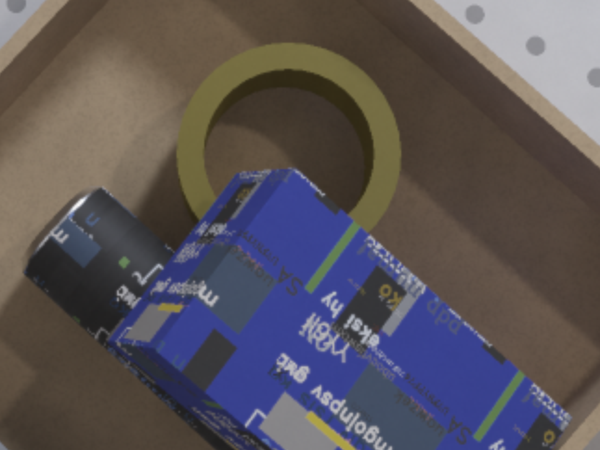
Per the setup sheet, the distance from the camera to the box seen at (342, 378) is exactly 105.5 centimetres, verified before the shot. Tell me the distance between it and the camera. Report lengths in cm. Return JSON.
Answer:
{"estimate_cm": 105.5}
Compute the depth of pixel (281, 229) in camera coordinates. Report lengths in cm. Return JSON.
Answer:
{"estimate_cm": 104.1}
